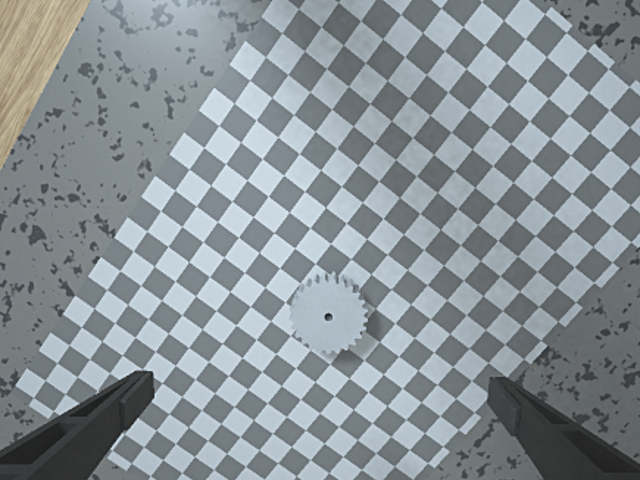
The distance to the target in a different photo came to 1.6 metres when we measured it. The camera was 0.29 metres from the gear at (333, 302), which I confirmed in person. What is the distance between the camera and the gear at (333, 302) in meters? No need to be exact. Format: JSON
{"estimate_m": 0.29}
